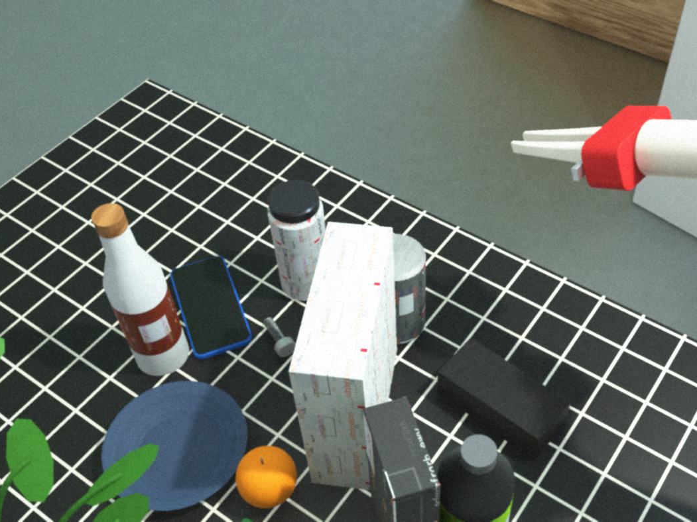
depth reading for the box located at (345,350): 29.1 inches
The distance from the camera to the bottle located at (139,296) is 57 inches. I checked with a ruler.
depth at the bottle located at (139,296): 57 inches
